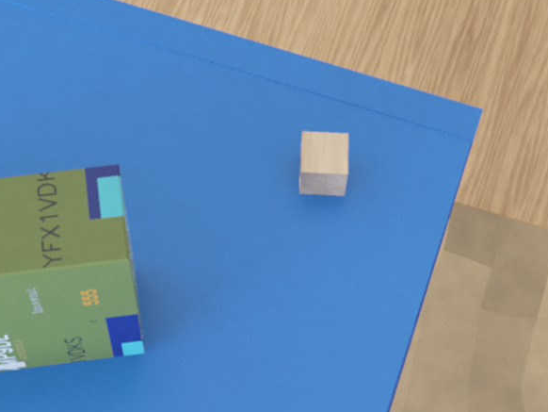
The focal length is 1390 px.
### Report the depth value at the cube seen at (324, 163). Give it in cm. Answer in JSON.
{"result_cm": 56}

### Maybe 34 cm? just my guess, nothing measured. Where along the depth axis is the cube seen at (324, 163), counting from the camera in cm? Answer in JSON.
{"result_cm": 56}

